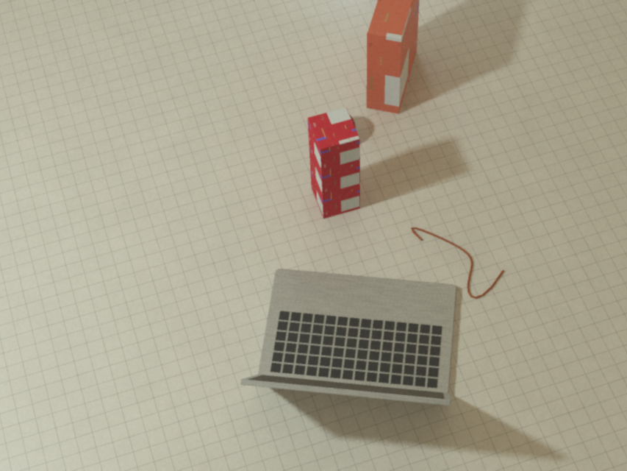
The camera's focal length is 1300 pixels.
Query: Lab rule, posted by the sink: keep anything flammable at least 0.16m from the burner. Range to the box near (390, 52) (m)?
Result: 2.2m, roughly.
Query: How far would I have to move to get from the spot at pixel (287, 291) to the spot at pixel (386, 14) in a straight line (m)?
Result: Close to 0.5m.
